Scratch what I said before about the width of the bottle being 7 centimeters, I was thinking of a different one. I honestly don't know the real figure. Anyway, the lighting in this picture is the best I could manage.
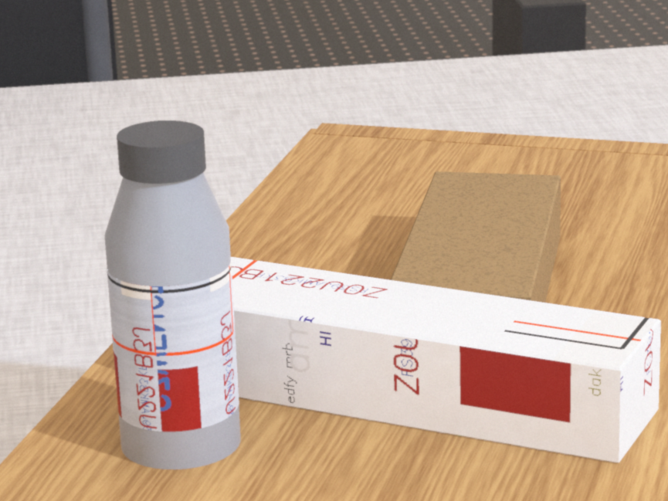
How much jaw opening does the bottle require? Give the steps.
Distance ~ 73.8 cm
Opposite edges: (109, 298), (231, 291)
Apparent size = sqrt((231 - 109)**2 + (298 - 291)**2) = 122 px
Focal length ~ 2100 px
Physical size = distance * apparent size / focal length = 73.8 * 122 / 2100 = 4.3 cm
